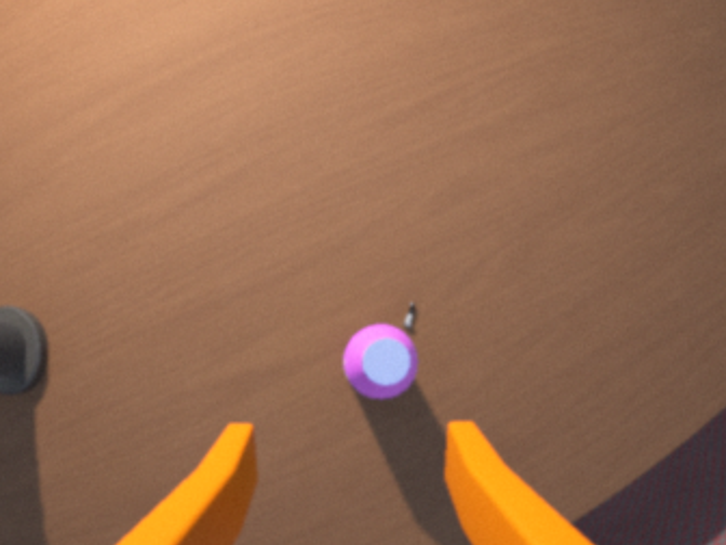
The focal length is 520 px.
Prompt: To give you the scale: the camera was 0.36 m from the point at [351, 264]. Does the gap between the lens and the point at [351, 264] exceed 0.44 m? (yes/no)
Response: No.

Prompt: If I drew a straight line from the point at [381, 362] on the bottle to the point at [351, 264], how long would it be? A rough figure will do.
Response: 0.12 m

